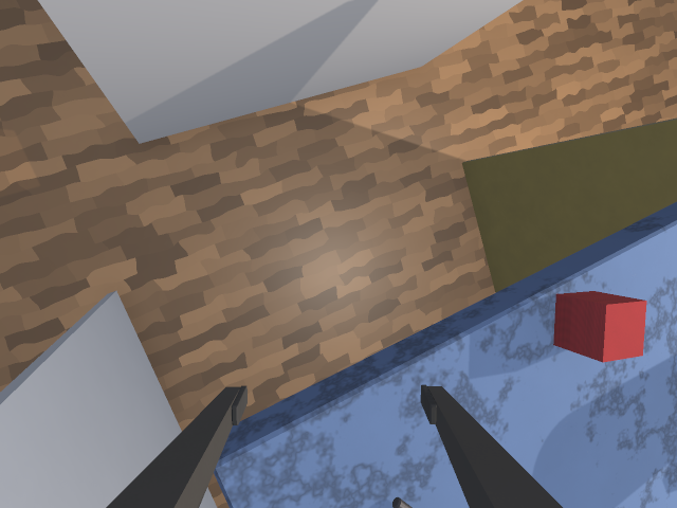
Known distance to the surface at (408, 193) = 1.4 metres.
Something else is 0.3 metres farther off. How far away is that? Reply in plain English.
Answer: It works out to 1.7 metres.
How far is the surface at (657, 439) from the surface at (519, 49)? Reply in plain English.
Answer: 1.526 metres
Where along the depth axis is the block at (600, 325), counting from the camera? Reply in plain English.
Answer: 0.276 metres from the camera.
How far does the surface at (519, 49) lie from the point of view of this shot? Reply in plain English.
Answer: It's 1.508 metres away.
